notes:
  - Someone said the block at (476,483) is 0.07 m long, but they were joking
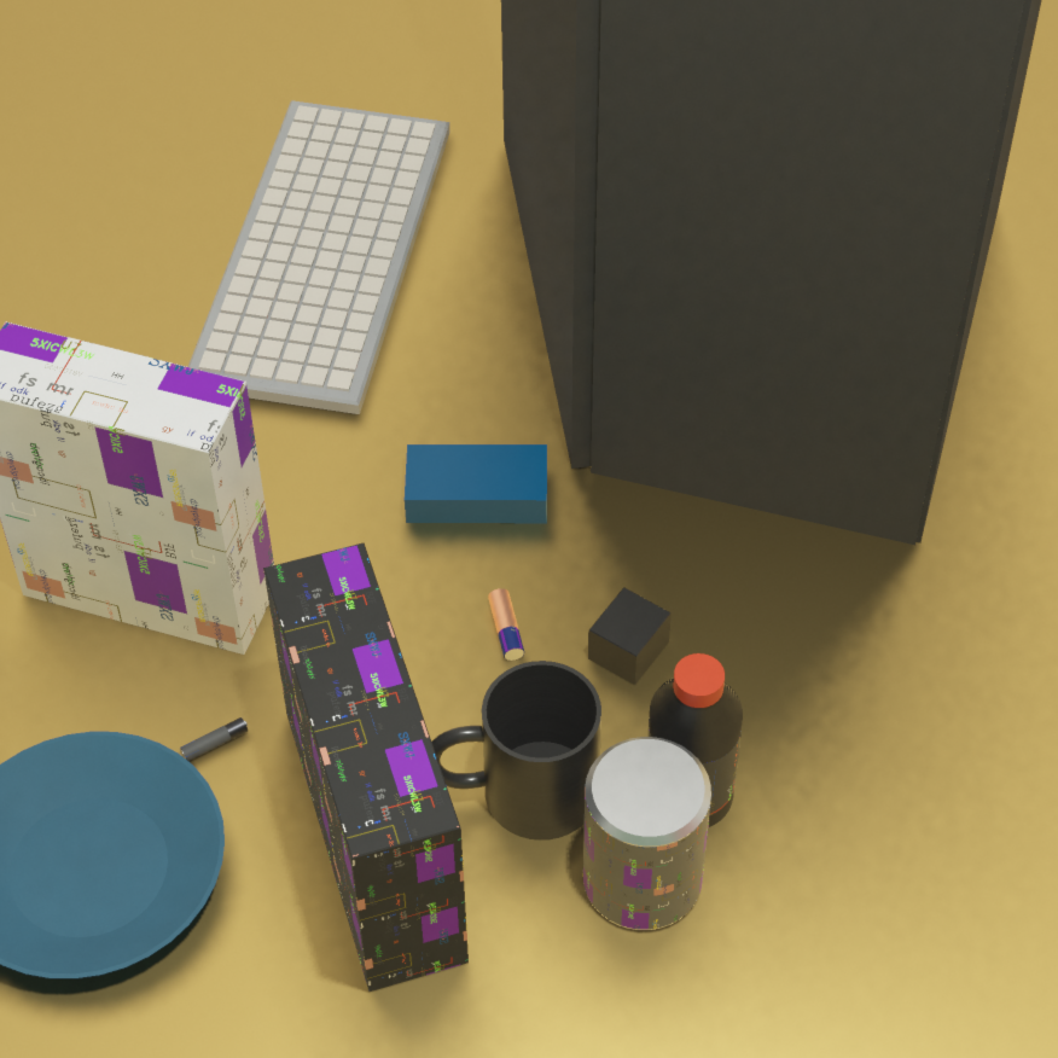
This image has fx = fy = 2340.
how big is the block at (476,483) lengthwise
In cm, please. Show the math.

Depth ~ 161.5 cm
Opposite edges: (405, 483), (546, 483)
Size in the image = 546 - 405 = 141 px
Real size = depth * size in the image / focal length = 161.5 * 141 / 2340 = 9.7 cm
